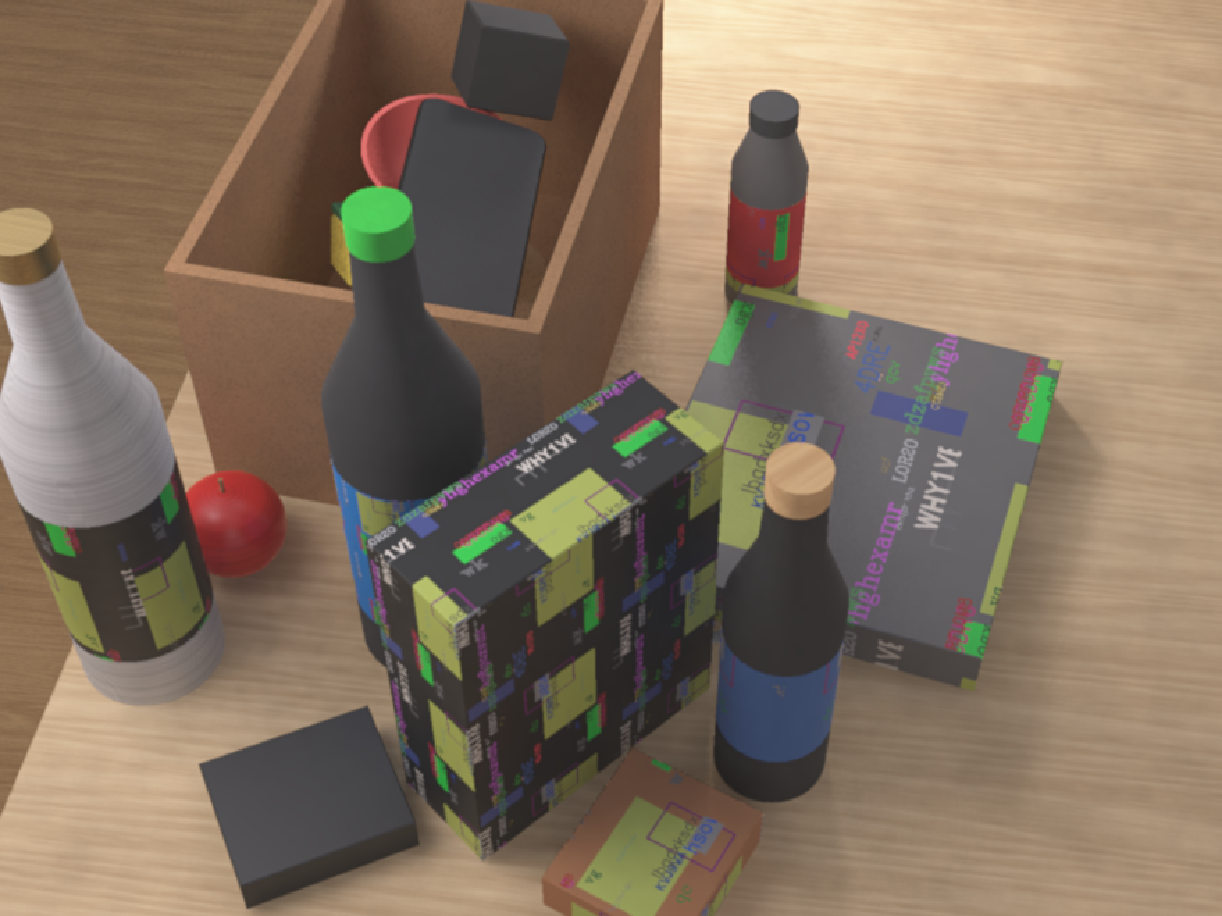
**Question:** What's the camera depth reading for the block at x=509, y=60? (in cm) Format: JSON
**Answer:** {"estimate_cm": 108}

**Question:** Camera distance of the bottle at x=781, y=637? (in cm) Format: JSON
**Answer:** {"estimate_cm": 85.6}

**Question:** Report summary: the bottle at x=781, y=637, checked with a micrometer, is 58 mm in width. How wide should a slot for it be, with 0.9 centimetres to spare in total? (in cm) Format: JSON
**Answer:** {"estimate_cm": 6.7}

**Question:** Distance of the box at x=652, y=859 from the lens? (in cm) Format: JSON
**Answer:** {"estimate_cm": 91.2}

